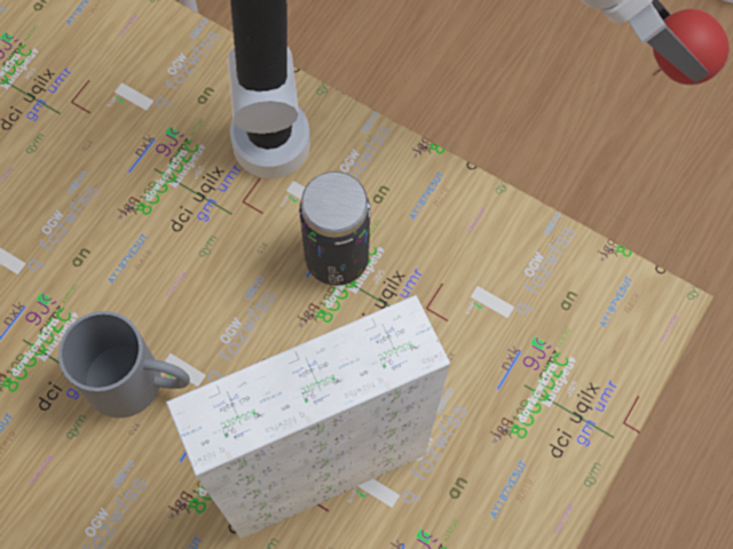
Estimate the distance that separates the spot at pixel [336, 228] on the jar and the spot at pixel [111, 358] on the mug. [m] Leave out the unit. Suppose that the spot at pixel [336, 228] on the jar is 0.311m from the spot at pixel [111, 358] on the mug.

0.311

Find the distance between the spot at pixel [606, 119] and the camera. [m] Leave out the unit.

2.275

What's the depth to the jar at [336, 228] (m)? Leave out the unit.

1.151

